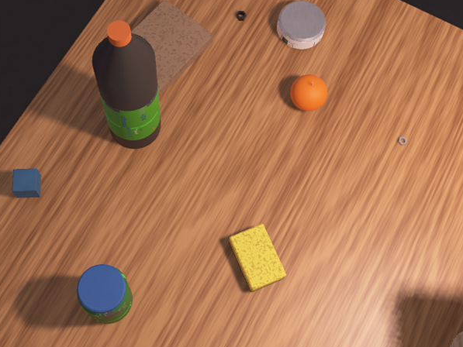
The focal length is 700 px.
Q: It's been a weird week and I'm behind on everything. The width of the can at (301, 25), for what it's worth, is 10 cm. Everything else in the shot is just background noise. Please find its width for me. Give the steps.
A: Physical size = 10.0 cm, as given
So the width is 10.0 cm.
